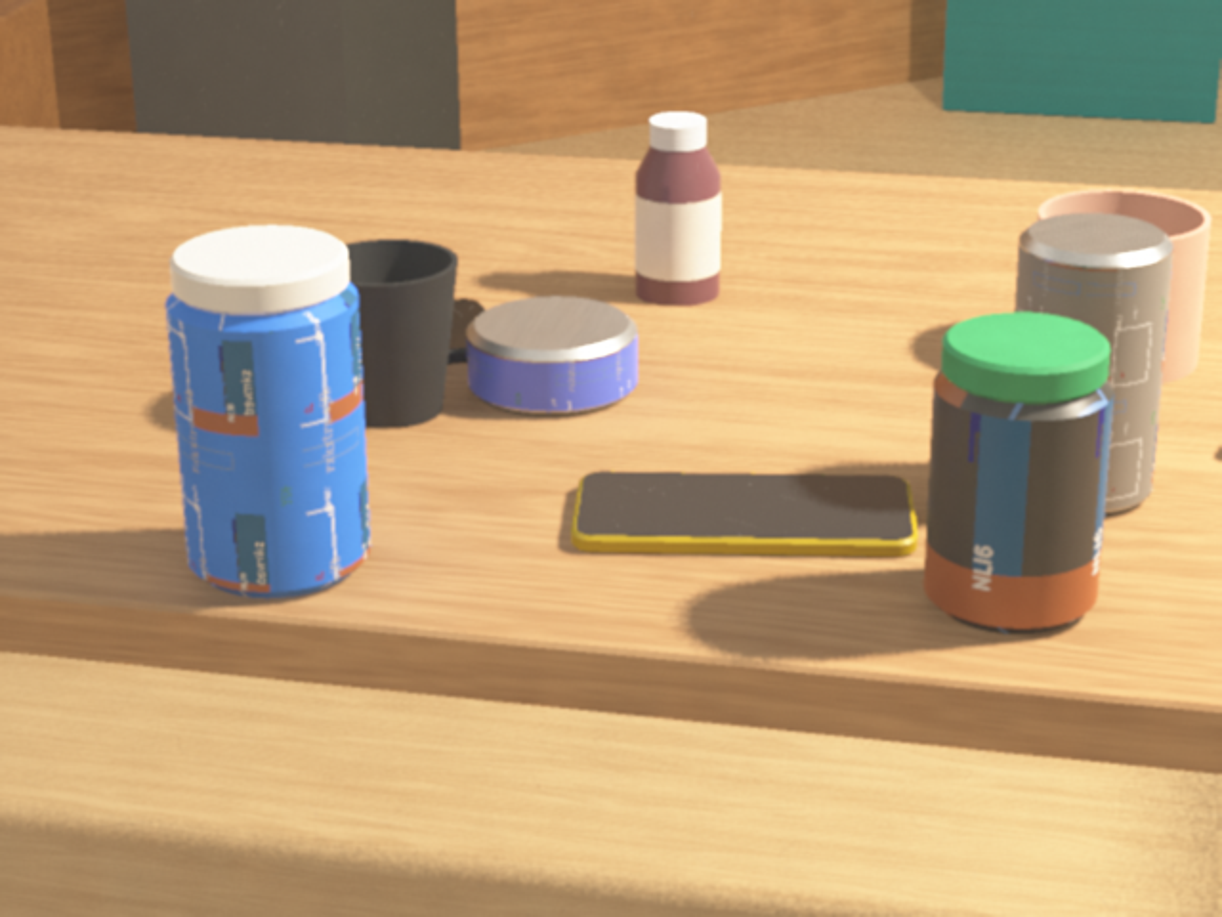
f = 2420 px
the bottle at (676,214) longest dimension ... 104 millimeters.
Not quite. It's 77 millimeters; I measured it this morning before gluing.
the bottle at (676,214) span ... 77 millimeters.
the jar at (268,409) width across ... 55 millimeters.
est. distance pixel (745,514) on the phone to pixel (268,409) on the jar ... 163 millimeters.
